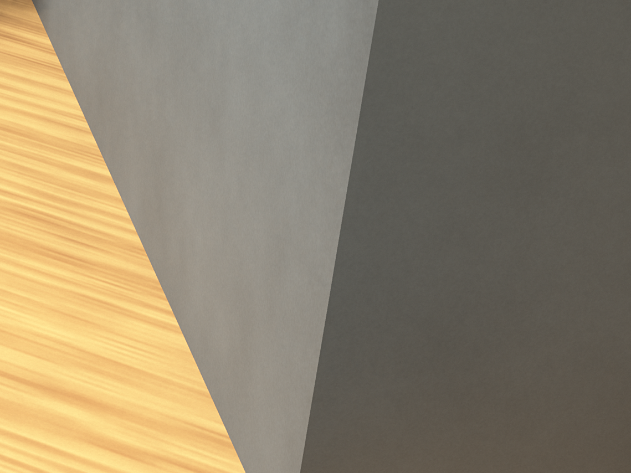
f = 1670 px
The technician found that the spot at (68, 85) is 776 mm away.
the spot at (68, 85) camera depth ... 776 mm
